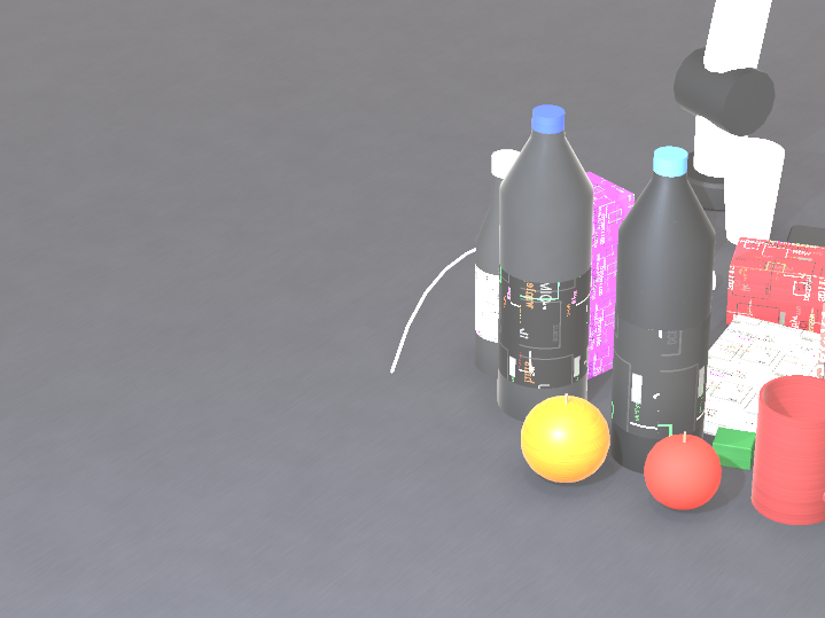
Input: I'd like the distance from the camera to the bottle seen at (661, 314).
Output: 1.95 meters
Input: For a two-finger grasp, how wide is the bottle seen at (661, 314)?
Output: 0.09 meters
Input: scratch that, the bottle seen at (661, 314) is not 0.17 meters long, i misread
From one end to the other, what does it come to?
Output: 0.28 meters
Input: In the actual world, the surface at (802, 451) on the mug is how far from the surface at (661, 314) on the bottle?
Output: 0.17 meters
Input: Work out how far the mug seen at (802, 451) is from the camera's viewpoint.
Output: 1.93 meters
